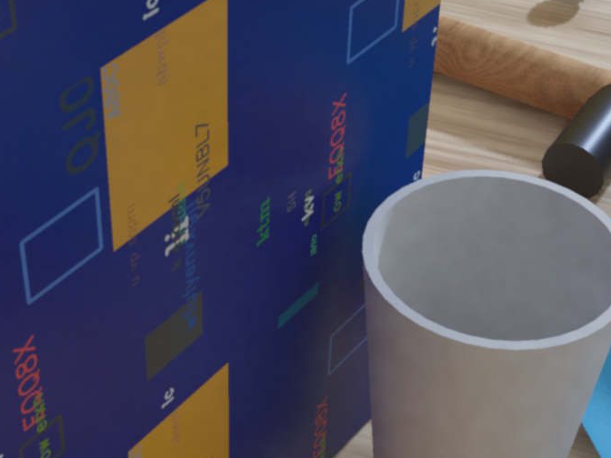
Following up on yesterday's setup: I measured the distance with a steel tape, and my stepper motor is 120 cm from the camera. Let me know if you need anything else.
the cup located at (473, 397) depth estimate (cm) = 37.7
